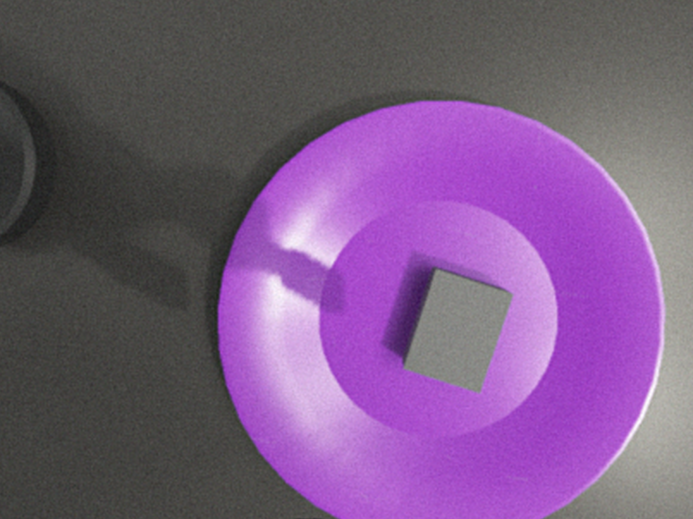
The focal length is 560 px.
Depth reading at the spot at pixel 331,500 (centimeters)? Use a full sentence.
The spot at pixel 331,500 is at a depth of 27.2 centimetres.
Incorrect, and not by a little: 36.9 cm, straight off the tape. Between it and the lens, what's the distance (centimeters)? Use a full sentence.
The spot at pixel 331,500 has a depth from the camera of 36.9 centimetres.
